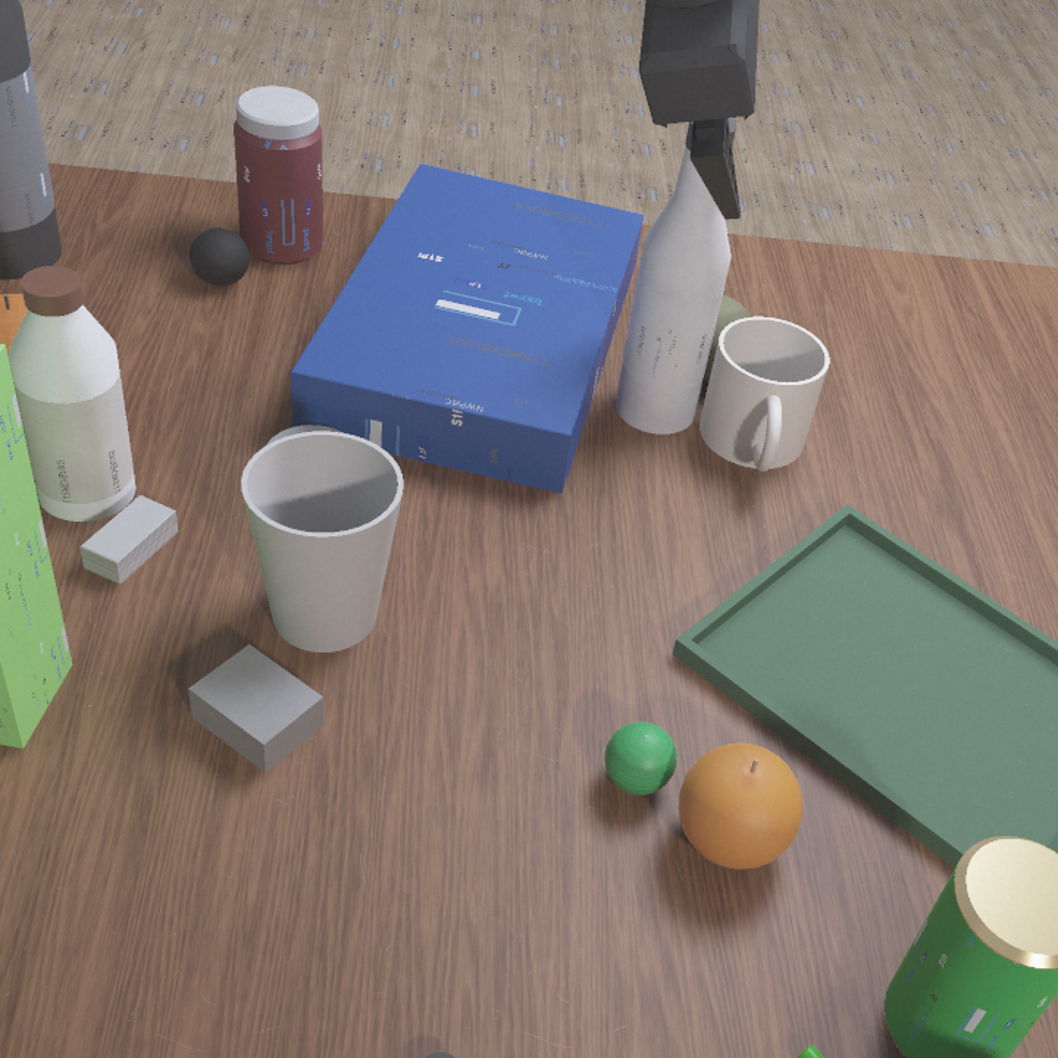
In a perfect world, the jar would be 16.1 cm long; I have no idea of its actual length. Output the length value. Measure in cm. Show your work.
Distance from the camera ≈ 101.2 cm
Edge pixels: (275, 88), (284, 264)
Span in the image = √((284 − 275)² + (264 − 88)²) = 176 px
Focal length ≈ 1340 px
True span = distance from the camera × span in the image ÷ focal length = 101.2 × 176 ÷ 1340 = 13.3 cm
